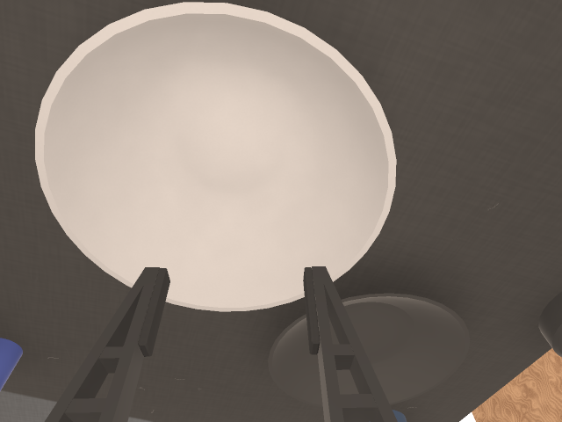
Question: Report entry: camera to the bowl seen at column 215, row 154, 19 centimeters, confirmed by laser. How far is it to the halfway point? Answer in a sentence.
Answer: Going by the figure you gave, it's 9.5 centimeters.

